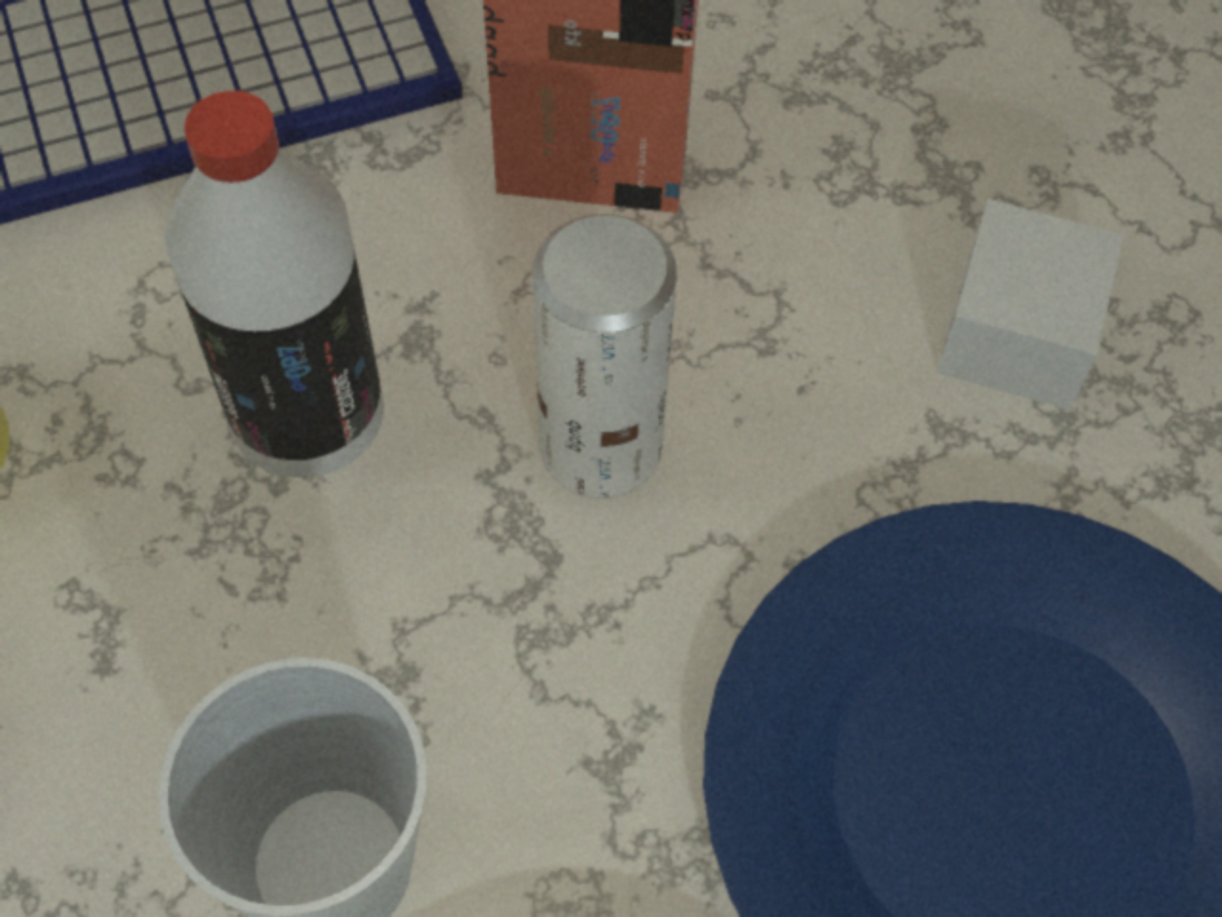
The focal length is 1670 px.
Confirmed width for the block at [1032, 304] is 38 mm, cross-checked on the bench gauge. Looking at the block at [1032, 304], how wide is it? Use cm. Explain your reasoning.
Real size = 3.8 cm (from the question)
There's nothing to calculate: the width is 3.8 cm.
